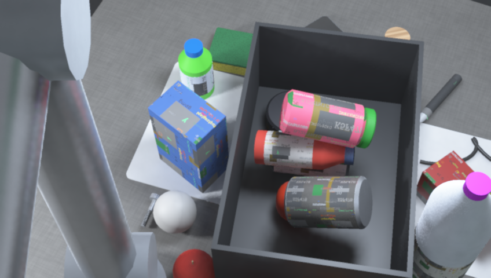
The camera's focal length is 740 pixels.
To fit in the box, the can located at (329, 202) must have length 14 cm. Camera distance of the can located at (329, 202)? about 102.3 cm
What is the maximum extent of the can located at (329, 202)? about 12.4 cm
